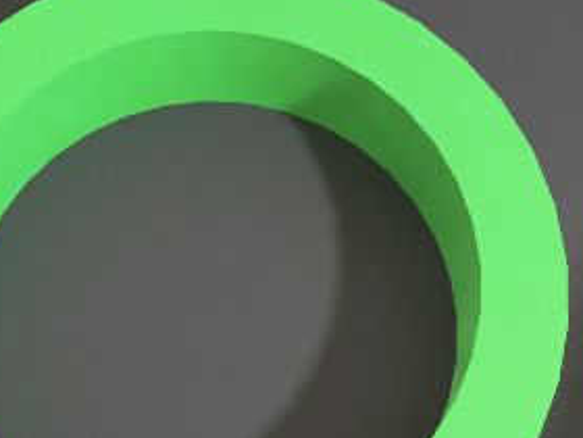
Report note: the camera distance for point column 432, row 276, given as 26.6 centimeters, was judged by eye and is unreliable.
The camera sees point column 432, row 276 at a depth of 22.7 centimeters.
